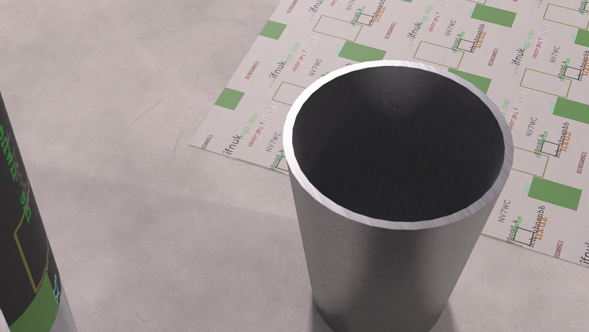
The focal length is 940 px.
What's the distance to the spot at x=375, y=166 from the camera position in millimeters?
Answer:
375mm
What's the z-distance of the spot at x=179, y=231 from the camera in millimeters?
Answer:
408mm
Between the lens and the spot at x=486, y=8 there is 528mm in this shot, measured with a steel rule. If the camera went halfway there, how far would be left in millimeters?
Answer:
264mm
